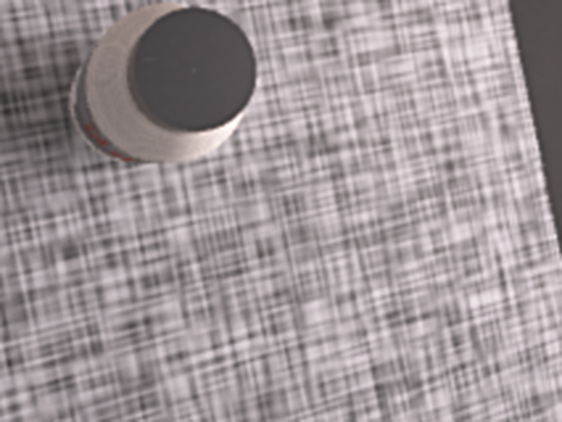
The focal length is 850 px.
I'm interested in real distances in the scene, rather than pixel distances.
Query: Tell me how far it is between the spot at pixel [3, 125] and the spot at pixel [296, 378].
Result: That's roughly 14.3 cm.
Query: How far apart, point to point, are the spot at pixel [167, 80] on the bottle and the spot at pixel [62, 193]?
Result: The distance is about 11.8 cm.
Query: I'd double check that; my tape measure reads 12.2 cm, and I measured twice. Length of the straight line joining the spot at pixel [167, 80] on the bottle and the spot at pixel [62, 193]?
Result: No need to estimate: it's 12.2 cm.
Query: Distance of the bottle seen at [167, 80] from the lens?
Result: It's 20.4 cm away.
